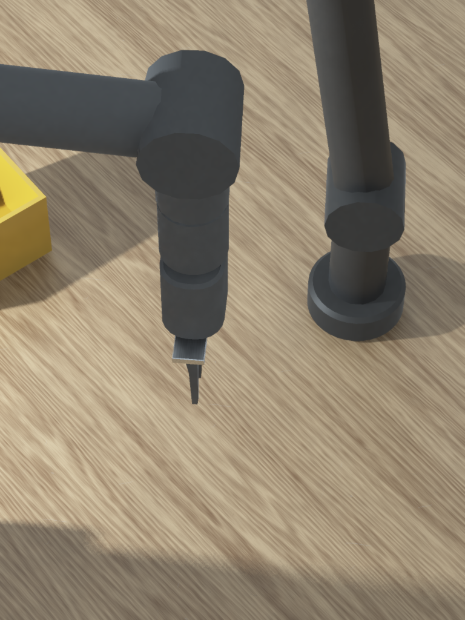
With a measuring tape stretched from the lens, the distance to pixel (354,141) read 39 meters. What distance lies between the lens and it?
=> About 1.6 meters, going by the photo. Is 39 meters a typo?
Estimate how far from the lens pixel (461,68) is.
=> 2 meters
